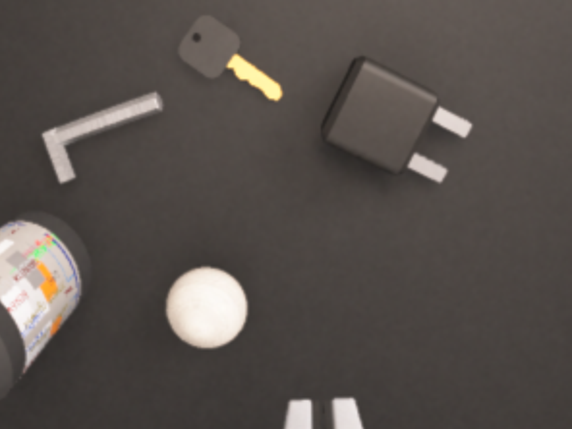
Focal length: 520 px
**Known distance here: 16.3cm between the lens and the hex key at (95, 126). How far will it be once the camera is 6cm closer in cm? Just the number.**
10.3

